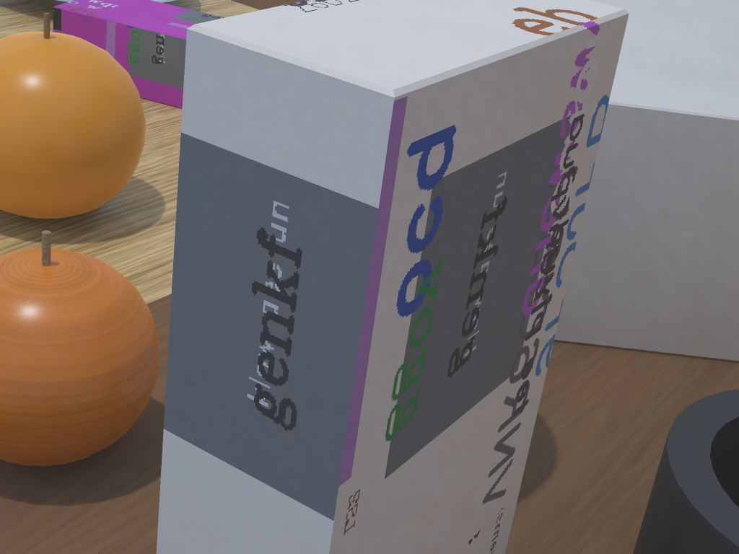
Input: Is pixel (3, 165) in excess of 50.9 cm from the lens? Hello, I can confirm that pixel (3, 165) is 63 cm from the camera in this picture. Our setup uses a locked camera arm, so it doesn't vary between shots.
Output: Yes
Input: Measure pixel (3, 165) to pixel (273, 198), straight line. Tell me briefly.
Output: Straight line: 41.7 cm.
